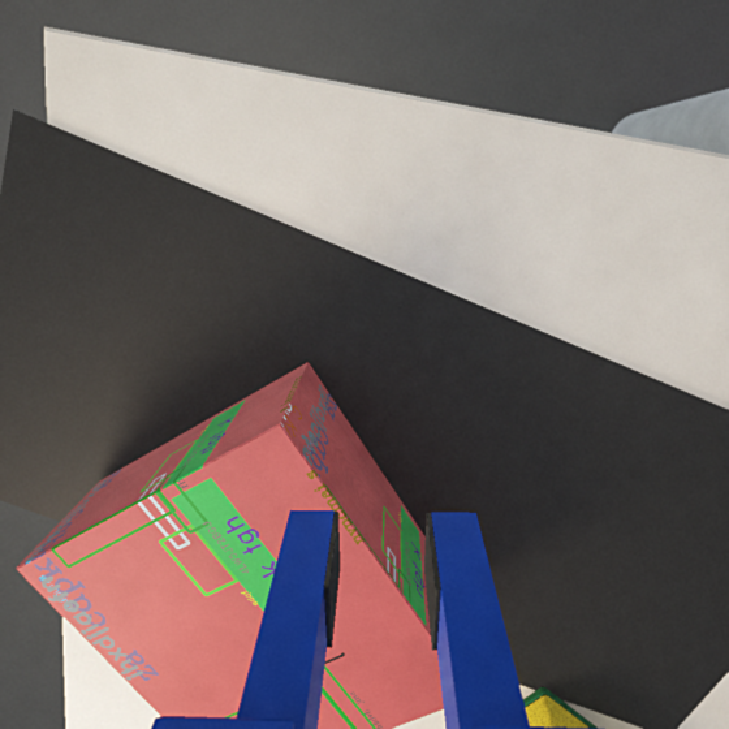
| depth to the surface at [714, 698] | 15.1 in |
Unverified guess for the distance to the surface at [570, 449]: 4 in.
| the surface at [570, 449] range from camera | 12.6 in |
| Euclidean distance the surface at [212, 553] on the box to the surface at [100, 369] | 5.4 in |
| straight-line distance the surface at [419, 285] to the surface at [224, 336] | 4.6 in |
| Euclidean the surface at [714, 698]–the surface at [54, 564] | 17.9 in |
